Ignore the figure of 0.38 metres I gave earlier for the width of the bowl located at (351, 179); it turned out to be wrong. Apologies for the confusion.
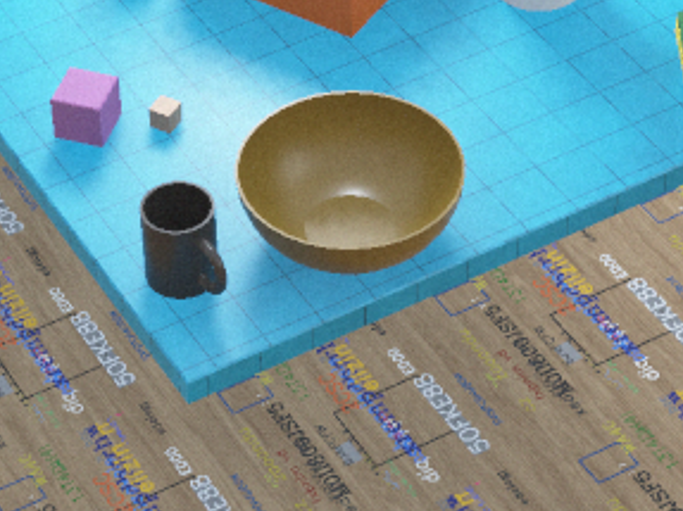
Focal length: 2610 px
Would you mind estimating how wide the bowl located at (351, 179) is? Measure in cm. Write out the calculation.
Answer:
Depth ≈ 229.4 cm
Edge pixels: (236, 181), (462, 181)
Span in the image = 462 - 236 = 226 px
True span = depth * span in the image / focal length = 229.4 * 226 / 2610 = 19.9 cm
